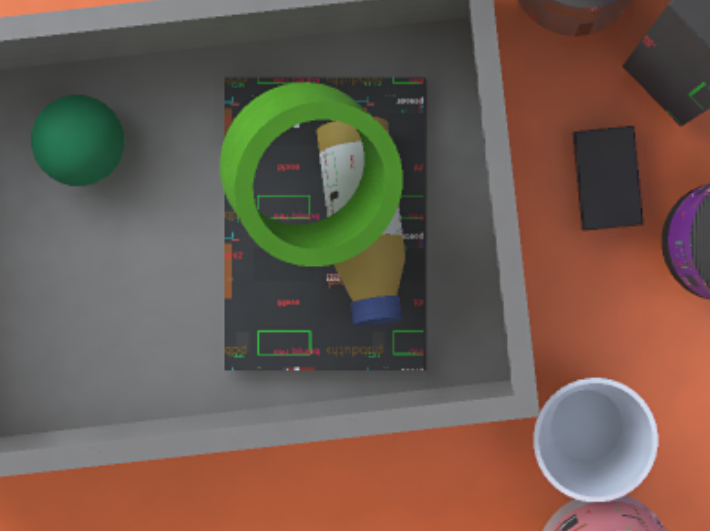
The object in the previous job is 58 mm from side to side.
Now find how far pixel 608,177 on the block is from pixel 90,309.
340 mm
